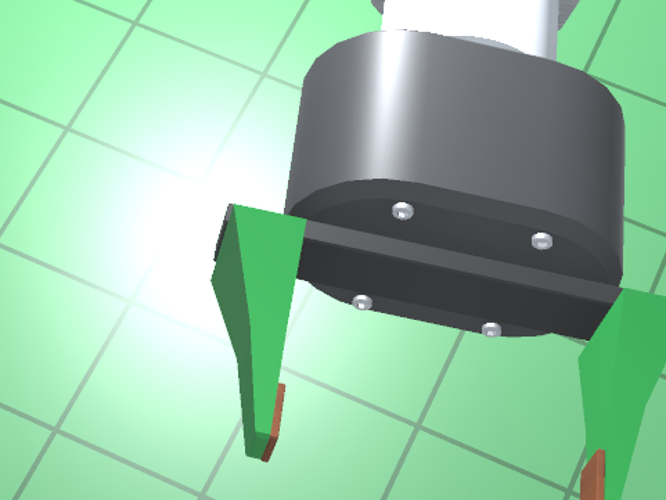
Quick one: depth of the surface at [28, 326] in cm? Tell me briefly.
About 58.2 cm.
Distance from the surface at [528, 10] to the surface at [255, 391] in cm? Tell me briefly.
~13.1 cm
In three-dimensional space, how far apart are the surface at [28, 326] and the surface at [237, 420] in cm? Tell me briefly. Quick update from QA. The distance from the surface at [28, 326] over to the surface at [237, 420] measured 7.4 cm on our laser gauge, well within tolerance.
7.4 cm
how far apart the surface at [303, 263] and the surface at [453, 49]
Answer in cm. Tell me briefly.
Straight line: 6.5 cm.
